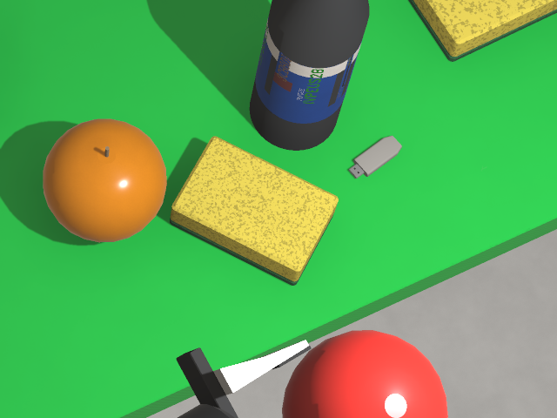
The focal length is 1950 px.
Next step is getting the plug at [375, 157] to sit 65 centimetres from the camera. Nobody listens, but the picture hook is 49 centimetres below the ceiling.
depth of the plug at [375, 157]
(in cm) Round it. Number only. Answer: 130
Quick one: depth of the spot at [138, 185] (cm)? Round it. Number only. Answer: 121
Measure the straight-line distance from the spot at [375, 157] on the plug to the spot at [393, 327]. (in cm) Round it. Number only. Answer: 95
